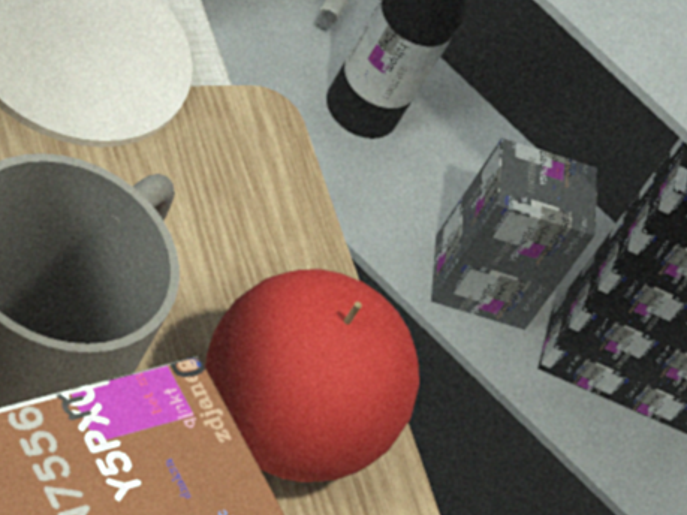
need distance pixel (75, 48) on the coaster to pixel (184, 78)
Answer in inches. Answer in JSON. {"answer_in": 1.7}
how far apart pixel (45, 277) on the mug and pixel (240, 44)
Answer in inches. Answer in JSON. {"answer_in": 53.3}
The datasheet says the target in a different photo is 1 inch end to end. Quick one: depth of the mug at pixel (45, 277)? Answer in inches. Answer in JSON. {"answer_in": 41.2}
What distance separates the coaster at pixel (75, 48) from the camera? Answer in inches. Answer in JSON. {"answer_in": 45.2}
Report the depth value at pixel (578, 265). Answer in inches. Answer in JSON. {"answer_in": 93.9}
